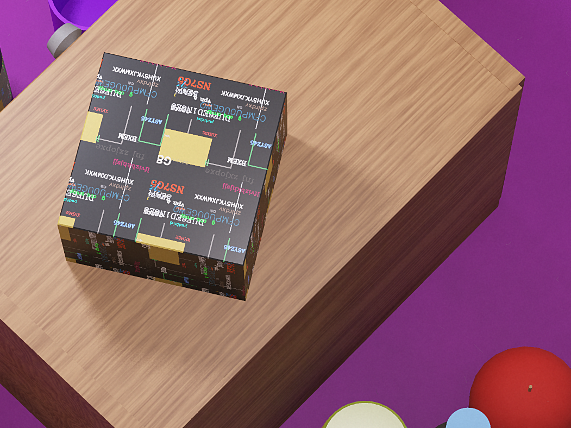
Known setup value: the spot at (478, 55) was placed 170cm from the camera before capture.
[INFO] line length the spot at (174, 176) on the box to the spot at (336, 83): 13cm.
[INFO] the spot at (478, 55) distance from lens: 170cm.
